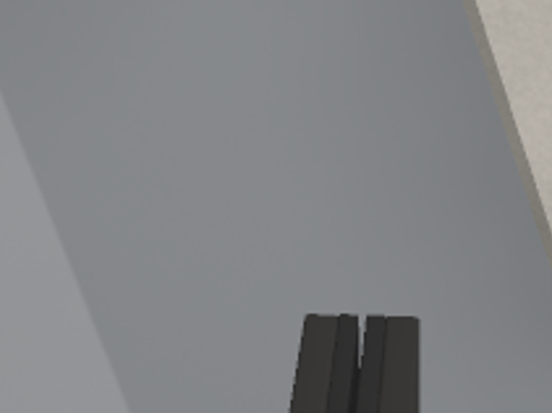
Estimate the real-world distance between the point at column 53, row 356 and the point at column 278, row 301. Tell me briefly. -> Straight line: 38 millimeters.
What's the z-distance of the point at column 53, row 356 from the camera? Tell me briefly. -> The point at column 53, row 356 sits about 241 millimeters away.
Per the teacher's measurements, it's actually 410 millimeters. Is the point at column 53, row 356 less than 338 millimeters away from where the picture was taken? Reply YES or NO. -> NO
